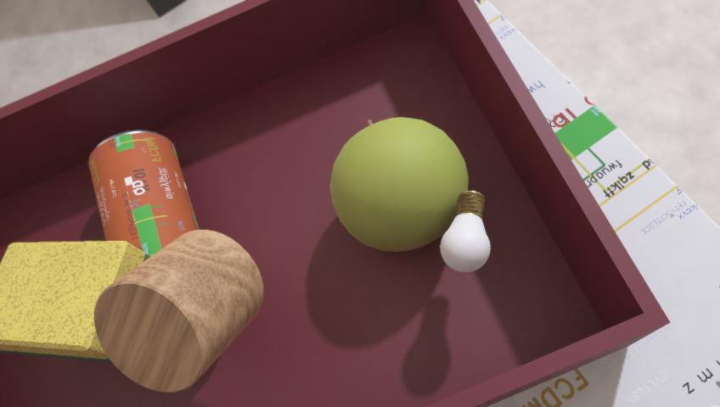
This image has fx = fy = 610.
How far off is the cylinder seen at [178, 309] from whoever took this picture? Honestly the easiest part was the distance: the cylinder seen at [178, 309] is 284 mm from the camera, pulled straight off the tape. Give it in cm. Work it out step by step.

Distance from the camera = 28.4 cm (given)
There's nothing to calculate: the depth is 28.4 cm.
